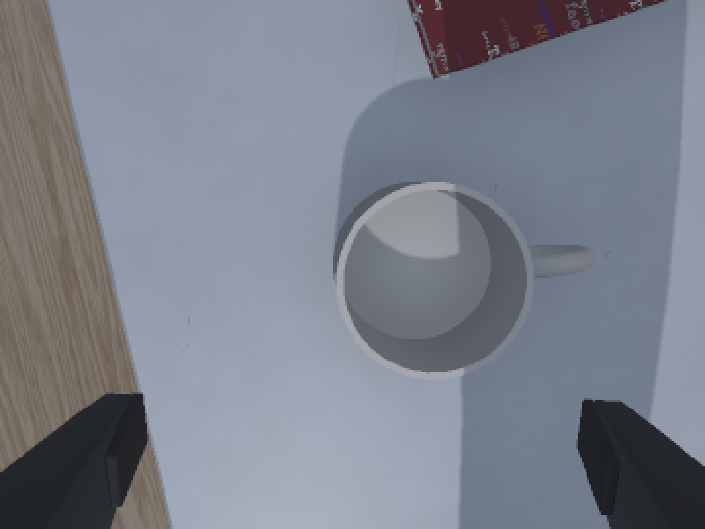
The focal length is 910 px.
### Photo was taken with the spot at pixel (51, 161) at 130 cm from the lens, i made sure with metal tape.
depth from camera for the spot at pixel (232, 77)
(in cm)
51.9

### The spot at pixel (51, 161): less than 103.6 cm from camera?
No.

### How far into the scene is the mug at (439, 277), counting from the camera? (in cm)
53

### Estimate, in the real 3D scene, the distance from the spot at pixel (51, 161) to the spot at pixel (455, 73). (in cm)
91.8

